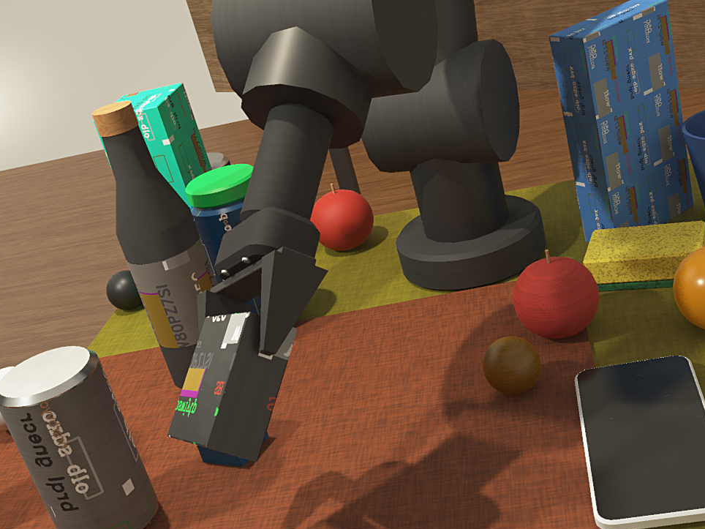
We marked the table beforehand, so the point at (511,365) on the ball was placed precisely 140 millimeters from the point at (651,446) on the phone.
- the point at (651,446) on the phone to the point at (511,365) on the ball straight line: 140 millimeters
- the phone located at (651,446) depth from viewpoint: 727 millimeters
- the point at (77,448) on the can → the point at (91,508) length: 53 millimeters
